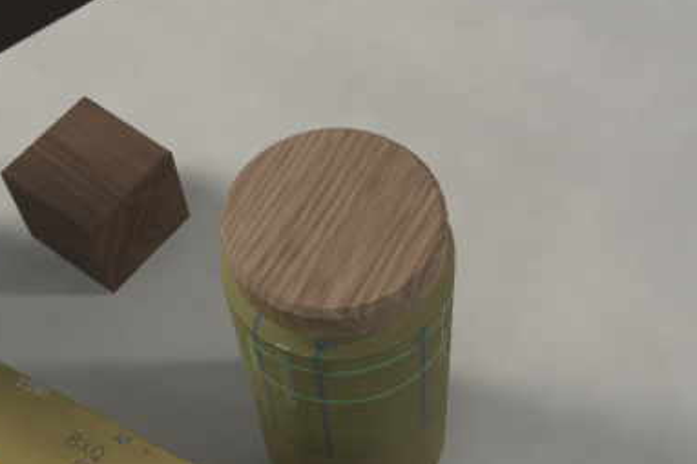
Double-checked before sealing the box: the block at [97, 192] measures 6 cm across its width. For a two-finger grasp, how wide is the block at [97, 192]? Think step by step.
Real size = 6.0 cm (as stated)
Answer: 6.0 cm
